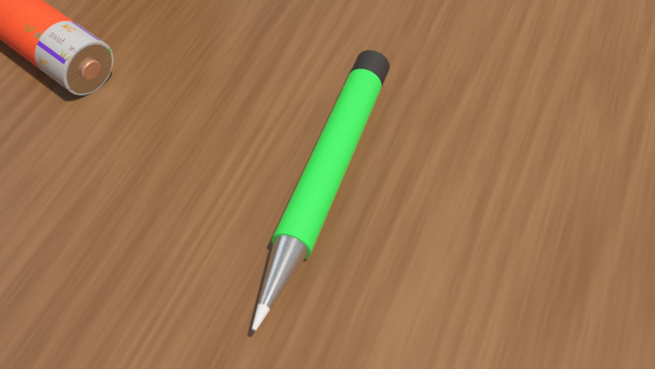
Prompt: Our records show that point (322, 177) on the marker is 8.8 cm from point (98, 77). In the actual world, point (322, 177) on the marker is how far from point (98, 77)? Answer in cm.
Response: Using the given value, 8.8 cm.

